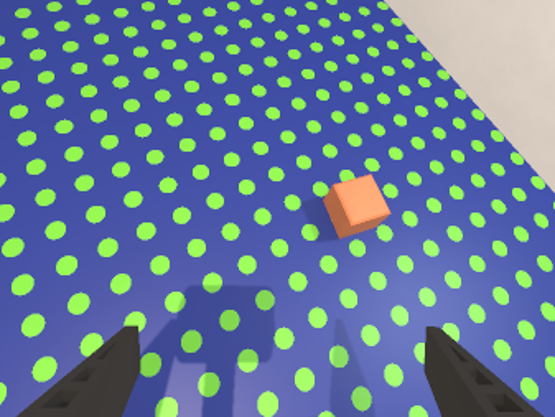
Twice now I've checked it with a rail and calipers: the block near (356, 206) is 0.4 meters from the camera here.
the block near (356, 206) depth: 0.4 meters
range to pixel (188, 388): 0.37 meters
